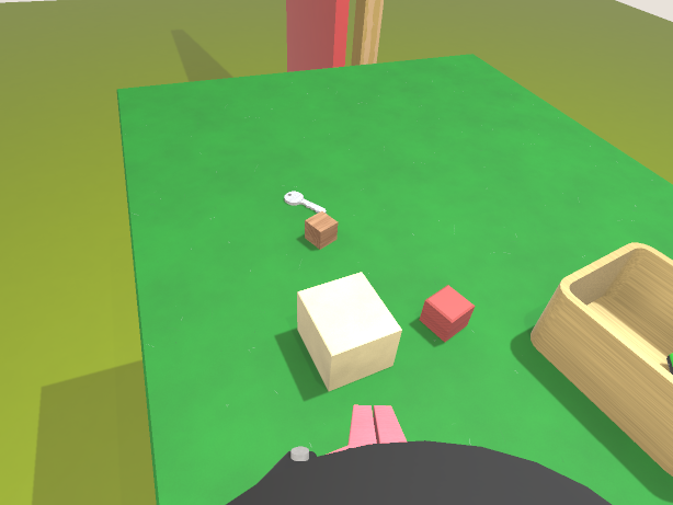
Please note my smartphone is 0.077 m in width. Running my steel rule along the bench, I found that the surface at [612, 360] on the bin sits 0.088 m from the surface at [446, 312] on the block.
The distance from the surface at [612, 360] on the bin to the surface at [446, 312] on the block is 0.088 m.
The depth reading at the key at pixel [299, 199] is 0.376 m.
